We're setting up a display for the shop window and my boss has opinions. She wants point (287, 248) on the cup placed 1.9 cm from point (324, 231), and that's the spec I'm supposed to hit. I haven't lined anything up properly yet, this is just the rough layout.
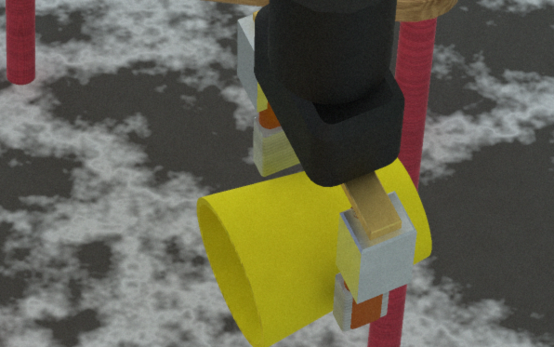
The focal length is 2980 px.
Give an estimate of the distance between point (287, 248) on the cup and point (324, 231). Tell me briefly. Estimated: 1.7 cm.
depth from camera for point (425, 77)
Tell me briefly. Depth: 234 cm.
